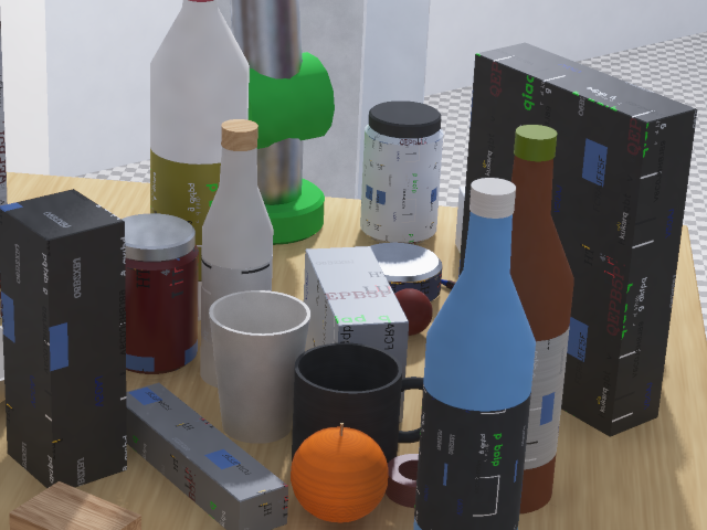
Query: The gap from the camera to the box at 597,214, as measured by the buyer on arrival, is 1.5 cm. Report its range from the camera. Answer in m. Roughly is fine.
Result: 1.5 cm can't be right. It looks like about 1.5 meters.
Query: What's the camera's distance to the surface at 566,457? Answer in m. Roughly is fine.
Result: Around 1.5 meters
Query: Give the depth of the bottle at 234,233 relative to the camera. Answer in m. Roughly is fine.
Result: Around 1.5 meters
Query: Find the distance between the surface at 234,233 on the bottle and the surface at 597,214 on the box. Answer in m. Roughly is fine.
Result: Around 0.3 meters
